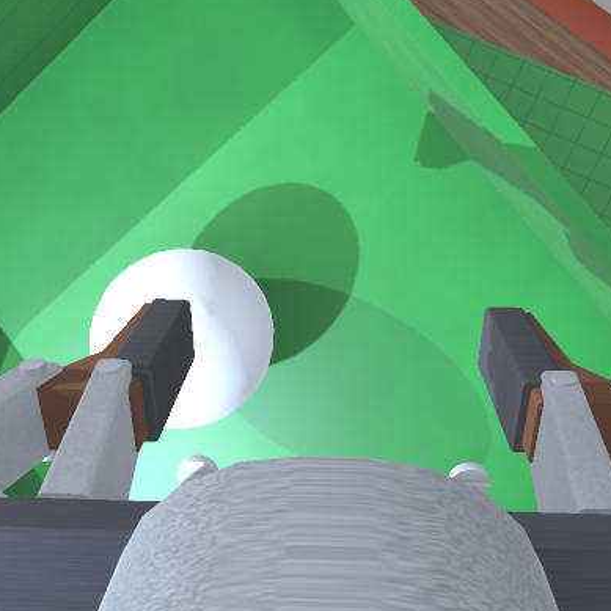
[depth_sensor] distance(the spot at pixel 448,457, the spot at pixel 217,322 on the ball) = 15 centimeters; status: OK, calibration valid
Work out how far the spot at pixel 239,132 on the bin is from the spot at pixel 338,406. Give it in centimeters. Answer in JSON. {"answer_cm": 16.3}
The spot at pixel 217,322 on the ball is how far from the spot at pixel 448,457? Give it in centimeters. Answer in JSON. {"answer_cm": 15}
